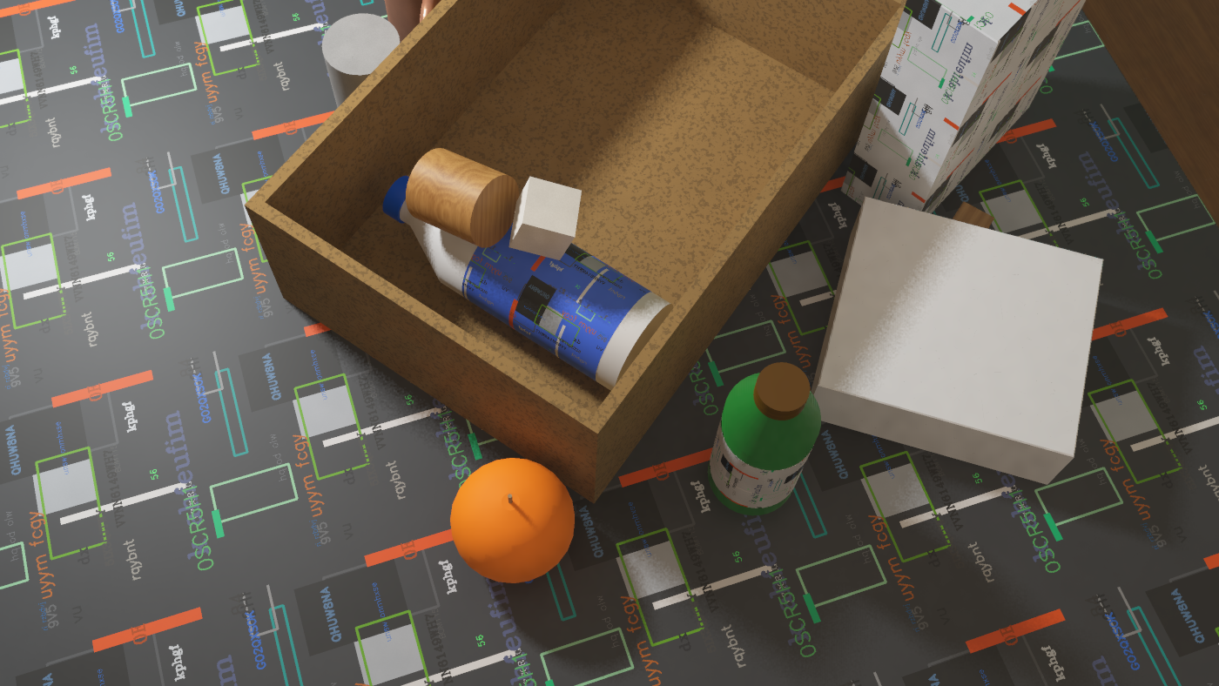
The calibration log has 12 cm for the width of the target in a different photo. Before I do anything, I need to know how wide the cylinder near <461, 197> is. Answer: about 4.6 cm
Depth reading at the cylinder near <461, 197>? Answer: about 79.1 cm
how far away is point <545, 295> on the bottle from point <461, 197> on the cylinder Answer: about 8.4 cm
